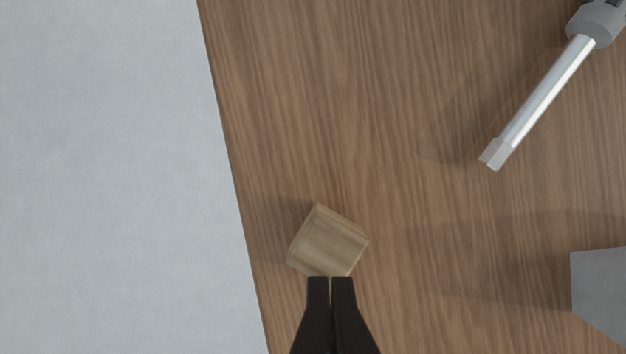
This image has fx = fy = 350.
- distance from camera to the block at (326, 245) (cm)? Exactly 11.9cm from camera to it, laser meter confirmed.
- 11.9cm
